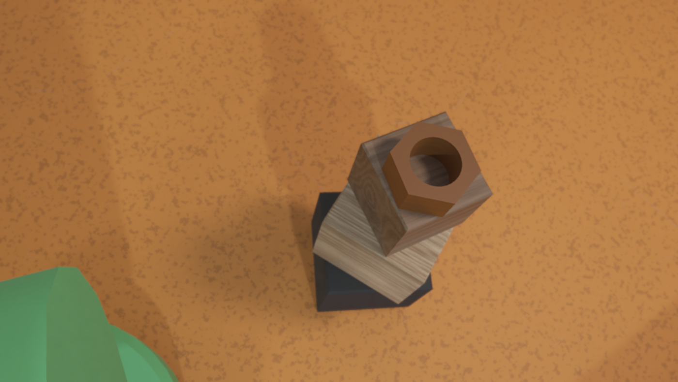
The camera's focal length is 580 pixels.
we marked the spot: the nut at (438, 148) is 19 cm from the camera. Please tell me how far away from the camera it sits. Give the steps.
Distance from the camera ≈ 19.0 cm (from the question)
So the depth is 19.0 cm.
